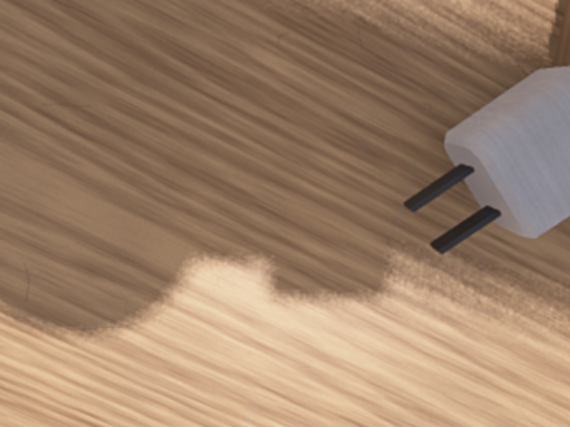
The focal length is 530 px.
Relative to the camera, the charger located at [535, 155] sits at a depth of 0.115 m.
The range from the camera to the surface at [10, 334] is 0.14 m.
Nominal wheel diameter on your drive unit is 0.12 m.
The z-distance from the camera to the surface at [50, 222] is 0.134 m.
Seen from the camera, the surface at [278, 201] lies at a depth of 0.138 m.
